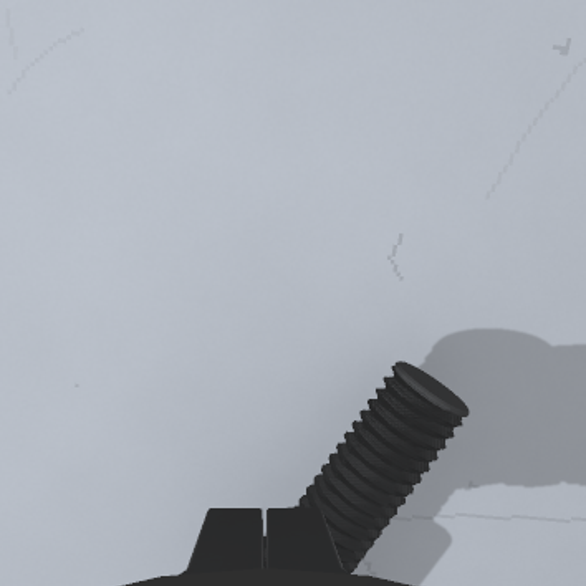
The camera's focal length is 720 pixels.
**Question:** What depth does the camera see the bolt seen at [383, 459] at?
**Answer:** 0.125 meters.

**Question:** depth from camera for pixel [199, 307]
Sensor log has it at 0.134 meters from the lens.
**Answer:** 0.134 meters.

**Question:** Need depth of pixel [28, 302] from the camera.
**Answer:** 0.131 meters.

